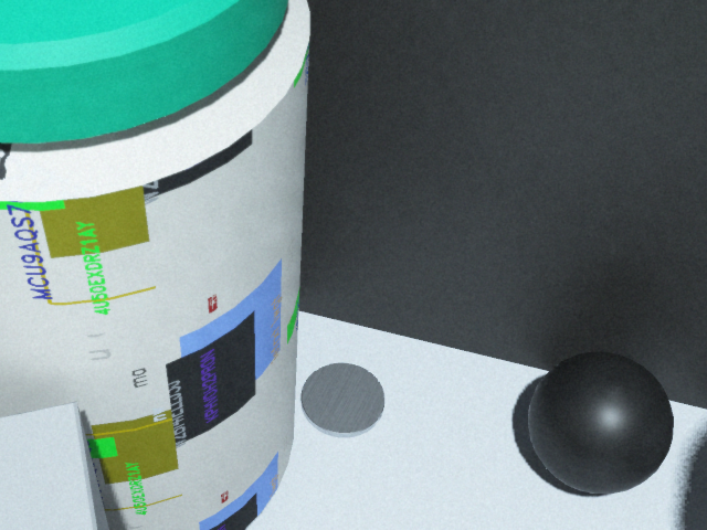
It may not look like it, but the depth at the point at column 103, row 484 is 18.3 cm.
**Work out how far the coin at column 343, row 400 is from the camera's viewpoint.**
approx. 24.8 cm

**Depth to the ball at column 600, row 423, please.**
approx. 21.8 cm

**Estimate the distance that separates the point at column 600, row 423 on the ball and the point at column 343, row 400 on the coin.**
approx. 6 cm

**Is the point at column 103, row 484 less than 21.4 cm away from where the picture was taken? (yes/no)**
yes

